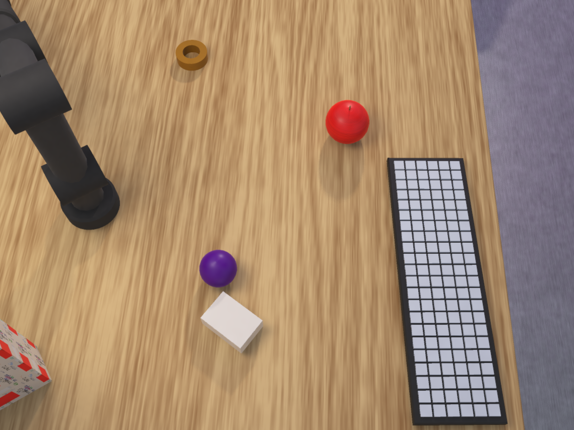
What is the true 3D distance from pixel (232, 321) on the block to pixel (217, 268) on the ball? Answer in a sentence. A string stretched from pixel (232, 321) on the block to pixel (217, 268) on the ball would measure 3.1 inches.
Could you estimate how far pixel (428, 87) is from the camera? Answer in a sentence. The camera sees pixel (428, 87) at a depth of 43.7 inches.
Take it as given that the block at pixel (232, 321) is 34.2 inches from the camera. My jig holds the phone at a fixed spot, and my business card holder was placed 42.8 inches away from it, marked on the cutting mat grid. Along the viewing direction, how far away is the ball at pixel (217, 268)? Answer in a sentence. The distance between the lens and the ball at pixel (217, 268) is 34.6 inches.
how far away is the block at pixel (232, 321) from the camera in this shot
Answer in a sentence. Relative to the camera, the block at pixel (232, 321) sits at a depth of 34.2 inches.
